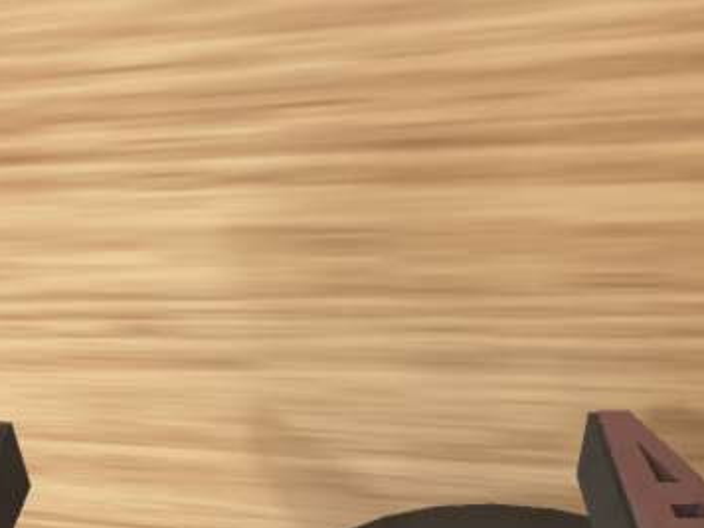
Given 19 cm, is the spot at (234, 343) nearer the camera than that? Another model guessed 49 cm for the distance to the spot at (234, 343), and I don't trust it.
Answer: yes
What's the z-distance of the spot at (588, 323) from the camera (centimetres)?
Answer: 11 cm
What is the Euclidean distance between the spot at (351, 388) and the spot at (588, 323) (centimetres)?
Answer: 4 cm
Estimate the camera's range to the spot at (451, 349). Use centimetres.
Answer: 12 cm
